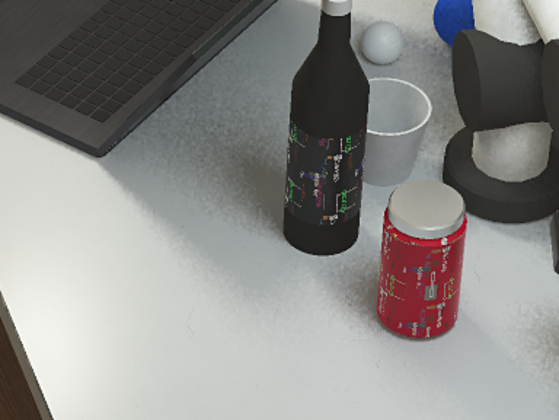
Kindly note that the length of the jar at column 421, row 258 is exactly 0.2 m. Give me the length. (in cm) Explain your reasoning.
Physical span: about 20.0 cm, as given
No estimate is needed, so the answer is 20.0 cm.
